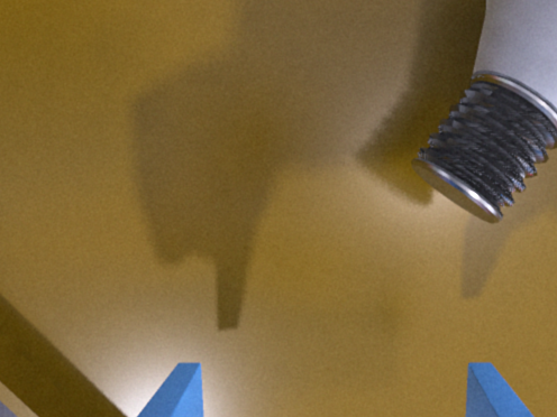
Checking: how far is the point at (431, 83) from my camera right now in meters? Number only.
0.14
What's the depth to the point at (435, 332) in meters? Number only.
0.15
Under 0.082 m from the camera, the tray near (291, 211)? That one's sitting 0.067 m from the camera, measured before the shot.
yes
